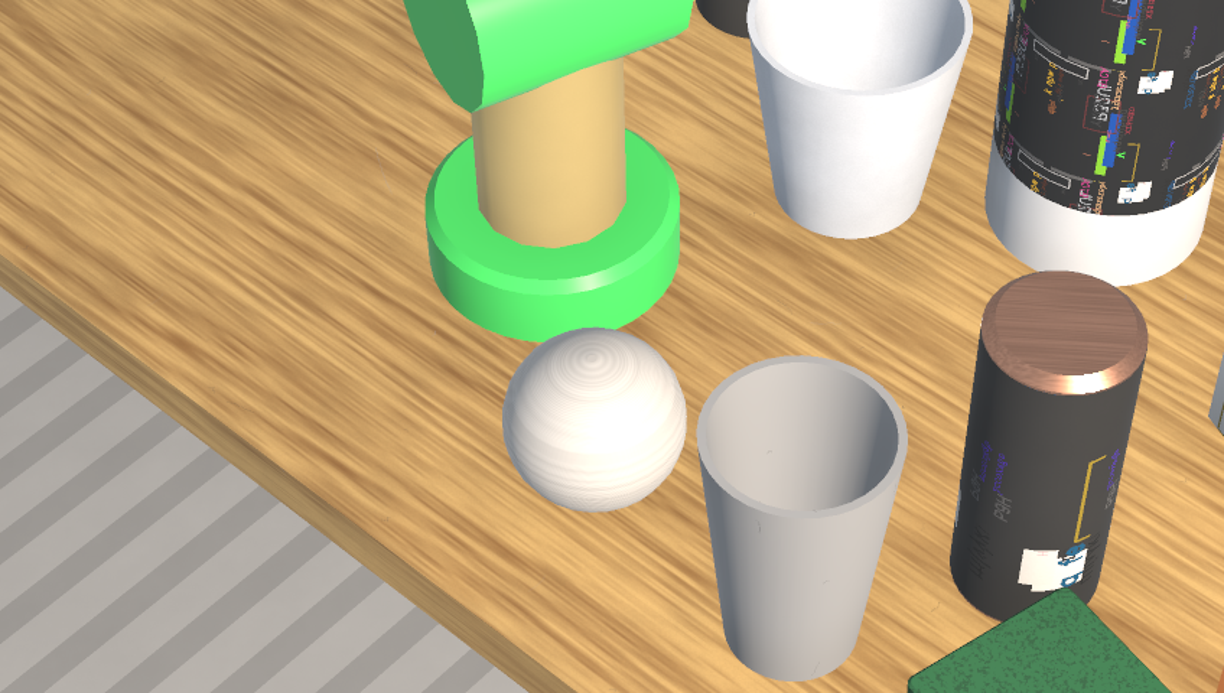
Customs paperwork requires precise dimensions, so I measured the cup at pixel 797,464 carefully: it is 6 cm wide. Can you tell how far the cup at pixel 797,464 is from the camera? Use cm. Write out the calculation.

Physical size ≈ 6.0 cm, as given
Opposite edges: (711, 530), (892, 504)
Apparent size = √((892 - 711)² + (530 - 504)²) = 183 px
Focal length ≈ 2570 px
Depth = focal length × physical size / apparent size = 2570 × 6.0 / 183 = 84.3 cm
